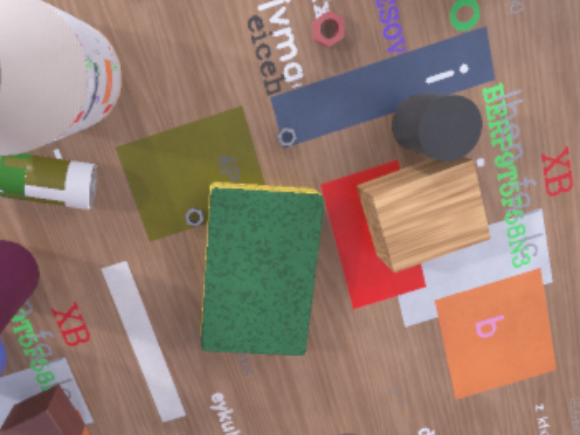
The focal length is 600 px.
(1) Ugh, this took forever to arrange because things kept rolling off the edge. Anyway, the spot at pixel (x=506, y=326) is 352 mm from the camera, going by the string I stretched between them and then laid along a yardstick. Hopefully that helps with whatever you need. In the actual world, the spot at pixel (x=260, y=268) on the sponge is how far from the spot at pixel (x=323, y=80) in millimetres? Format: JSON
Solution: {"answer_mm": 97}
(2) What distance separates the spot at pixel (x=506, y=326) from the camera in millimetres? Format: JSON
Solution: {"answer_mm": 352}
